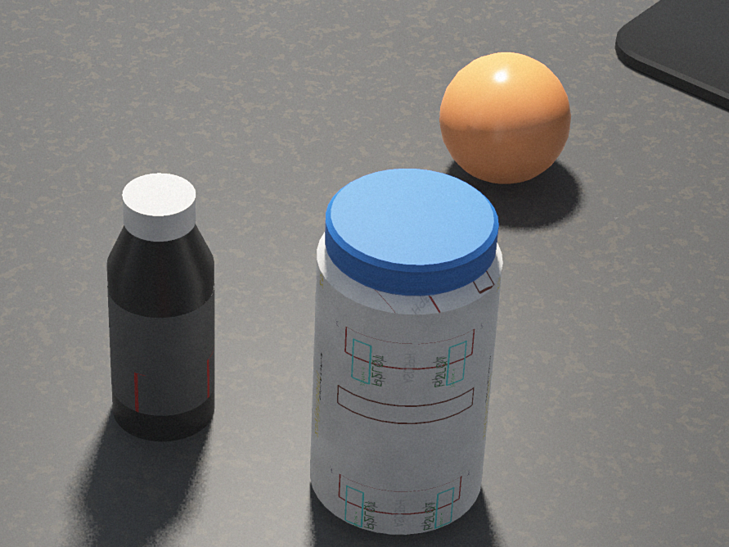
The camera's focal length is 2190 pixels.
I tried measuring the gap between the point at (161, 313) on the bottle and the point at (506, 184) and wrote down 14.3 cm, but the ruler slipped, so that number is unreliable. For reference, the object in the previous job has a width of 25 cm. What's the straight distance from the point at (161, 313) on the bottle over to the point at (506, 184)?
Close to 26.6 cm.
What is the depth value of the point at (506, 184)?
The point at (506, 184) sits about 111.4 cm away.
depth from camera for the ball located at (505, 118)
About 107 cm.
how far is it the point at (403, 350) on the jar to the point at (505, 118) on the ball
It comes to 25.6 cm.
